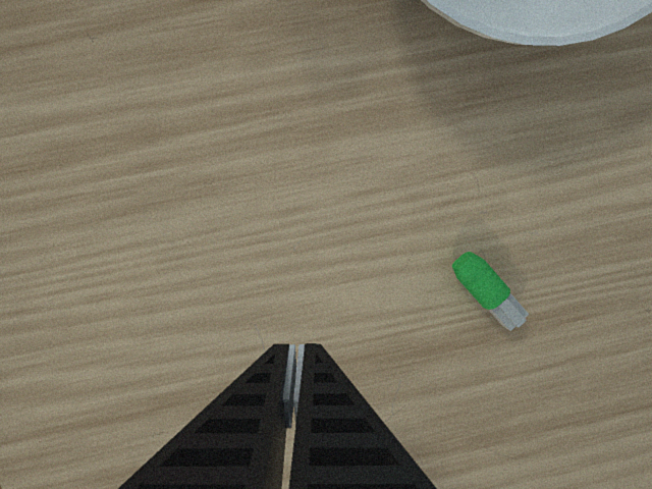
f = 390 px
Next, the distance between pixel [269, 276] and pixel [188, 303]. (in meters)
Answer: 0.039 m.
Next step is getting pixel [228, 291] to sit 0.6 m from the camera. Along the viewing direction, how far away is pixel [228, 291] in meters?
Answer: 0.181 m.
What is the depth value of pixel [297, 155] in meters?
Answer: 0.177 m.
